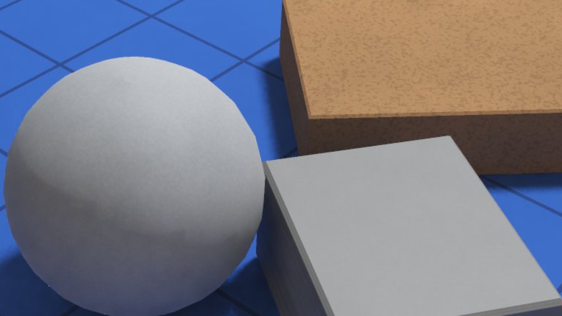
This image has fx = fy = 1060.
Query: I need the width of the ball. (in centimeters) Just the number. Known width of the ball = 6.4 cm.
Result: 6.4
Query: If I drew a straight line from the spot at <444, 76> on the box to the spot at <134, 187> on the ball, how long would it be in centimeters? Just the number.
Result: 13.3
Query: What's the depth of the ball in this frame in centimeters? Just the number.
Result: 24
